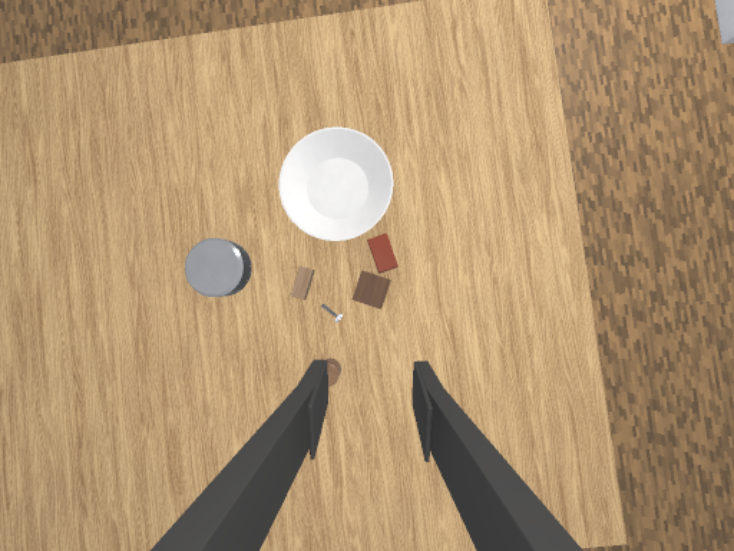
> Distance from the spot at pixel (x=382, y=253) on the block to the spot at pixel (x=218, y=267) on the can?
Around 9 in.
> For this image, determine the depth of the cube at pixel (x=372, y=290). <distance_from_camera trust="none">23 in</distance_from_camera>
Approximately 14 in.
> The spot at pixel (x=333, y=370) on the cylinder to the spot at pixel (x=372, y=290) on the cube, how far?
It comes to 5 in.
